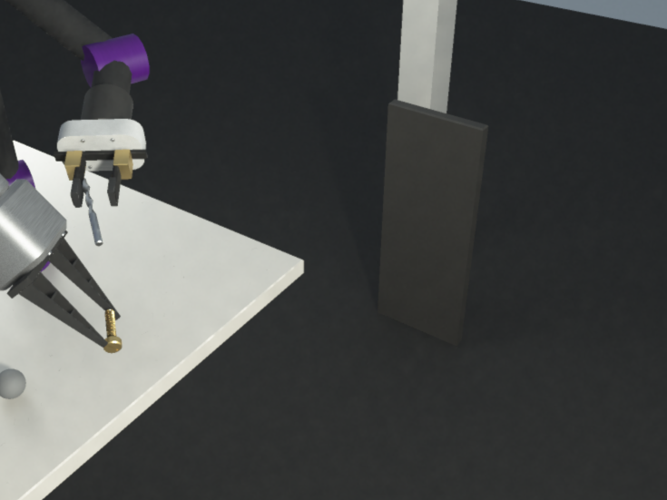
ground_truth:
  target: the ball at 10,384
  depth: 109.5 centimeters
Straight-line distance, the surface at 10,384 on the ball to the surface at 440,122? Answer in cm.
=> 134.7
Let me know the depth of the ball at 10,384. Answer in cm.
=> 109.5
